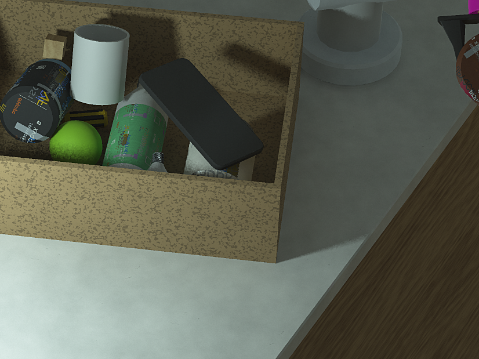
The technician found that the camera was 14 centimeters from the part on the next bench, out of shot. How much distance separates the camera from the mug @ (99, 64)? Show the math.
True size ≈ 6.6 cm
Edges: (72, 62), (126, 66)
Apparent size = √((126 - 72)² + (66 - 62)²) = 54 px
Focal length ≈ 1770 px
Depth = focal length × true size / apparent size = 1770 × 6.6 / 54 = 216.3 cm
